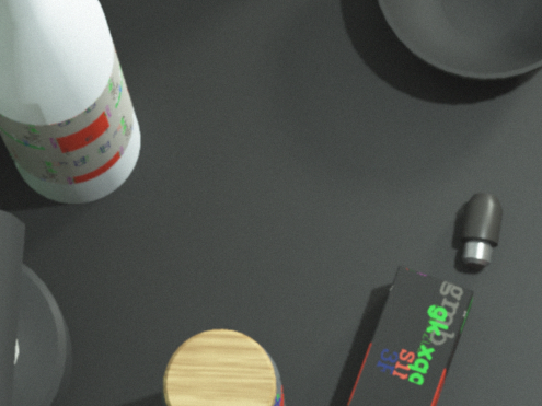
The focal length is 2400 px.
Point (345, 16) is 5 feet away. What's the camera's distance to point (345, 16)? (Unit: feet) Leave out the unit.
5
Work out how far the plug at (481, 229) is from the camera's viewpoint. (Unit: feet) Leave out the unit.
5
